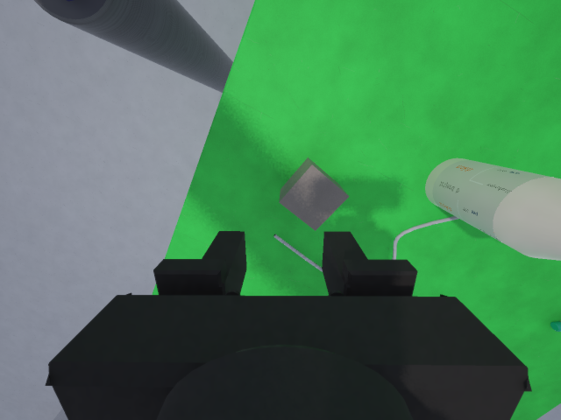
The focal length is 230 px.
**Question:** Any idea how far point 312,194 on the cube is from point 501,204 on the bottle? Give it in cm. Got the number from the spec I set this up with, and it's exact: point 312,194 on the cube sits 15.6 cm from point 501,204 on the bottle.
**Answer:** 15.6 cm

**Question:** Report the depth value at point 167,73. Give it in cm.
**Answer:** 104.5 cm

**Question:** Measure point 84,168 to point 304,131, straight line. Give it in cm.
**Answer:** 141.1 cm

